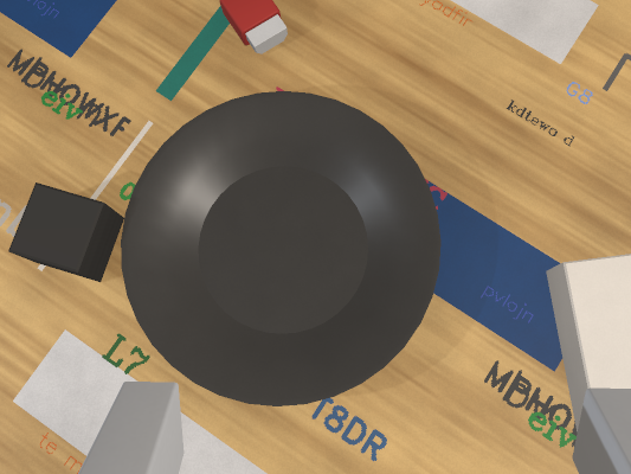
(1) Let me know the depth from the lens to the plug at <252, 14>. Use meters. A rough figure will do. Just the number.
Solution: 0.34
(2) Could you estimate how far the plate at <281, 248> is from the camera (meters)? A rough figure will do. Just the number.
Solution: 0.33
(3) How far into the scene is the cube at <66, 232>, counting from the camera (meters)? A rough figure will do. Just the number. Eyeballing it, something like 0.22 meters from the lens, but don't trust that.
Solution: 0.31
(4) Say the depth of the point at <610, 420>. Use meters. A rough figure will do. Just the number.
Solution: 0.11
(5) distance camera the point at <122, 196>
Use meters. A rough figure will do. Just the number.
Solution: 0.35
